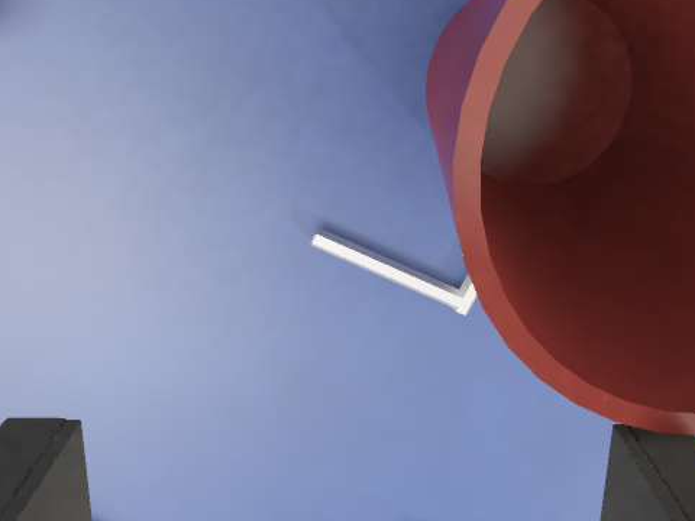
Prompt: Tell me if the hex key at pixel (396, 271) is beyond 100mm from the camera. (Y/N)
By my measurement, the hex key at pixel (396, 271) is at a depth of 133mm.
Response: Y

